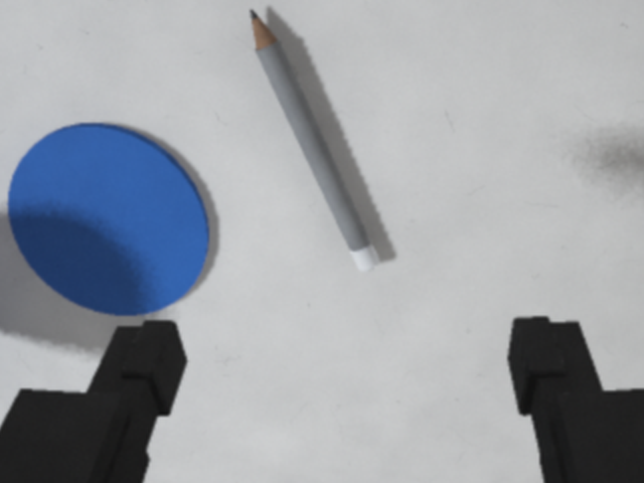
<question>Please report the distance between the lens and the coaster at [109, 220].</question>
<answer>233 mm.</answer>
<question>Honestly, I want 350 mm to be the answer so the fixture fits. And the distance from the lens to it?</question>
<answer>233 mm.</answer>
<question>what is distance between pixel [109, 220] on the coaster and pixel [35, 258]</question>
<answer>44 mm.</answer>
